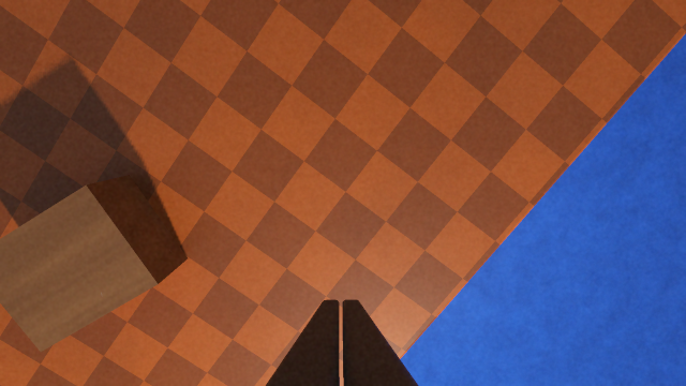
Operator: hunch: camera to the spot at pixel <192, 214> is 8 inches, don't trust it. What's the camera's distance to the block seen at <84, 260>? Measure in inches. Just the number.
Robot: 6
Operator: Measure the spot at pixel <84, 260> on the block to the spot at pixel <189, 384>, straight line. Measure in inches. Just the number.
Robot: 4
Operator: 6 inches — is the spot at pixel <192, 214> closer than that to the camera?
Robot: no
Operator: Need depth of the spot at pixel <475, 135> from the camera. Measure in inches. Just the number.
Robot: 7
